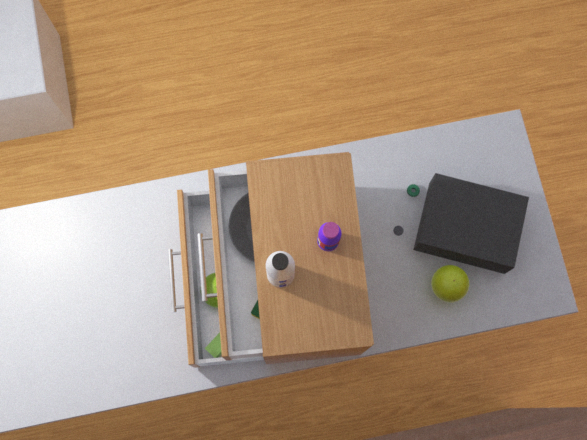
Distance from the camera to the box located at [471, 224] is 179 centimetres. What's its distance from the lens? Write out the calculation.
Distance ≈ 179.0 cm (as stated)
So the depth is 179.0 cm.
